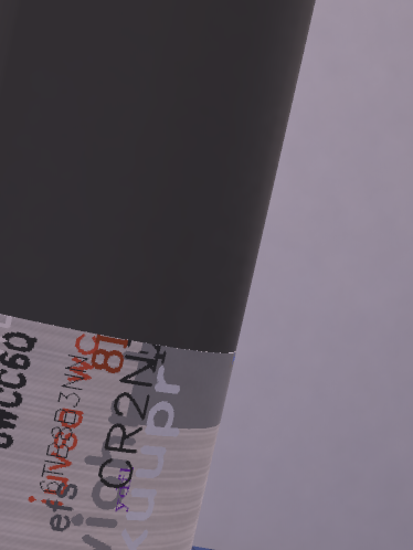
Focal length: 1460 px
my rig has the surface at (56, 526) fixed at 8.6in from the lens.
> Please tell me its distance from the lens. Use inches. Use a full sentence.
The range from the camera to the surface at (56, 526) is 8.6in.
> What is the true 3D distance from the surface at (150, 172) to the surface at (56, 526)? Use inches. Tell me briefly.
Straight-line distance, the surface at (150, 172) to the surface at (56, 526): 2.2in.
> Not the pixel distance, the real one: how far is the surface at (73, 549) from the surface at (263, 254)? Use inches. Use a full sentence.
The straight-line distance between the surface at (73, 549) and the surface at (263, 254) is 84.5in.
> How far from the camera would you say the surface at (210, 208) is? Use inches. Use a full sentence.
The camera is separated from the surface at (210, 208) by 8.9in.
